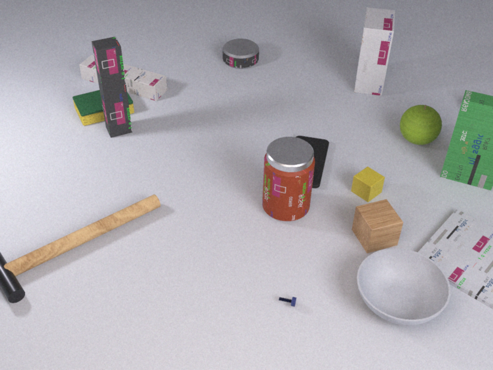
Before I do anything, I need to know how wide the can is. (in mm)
81 mm
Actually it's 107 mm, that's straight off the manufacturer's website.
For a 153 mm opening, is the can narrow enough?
Yes
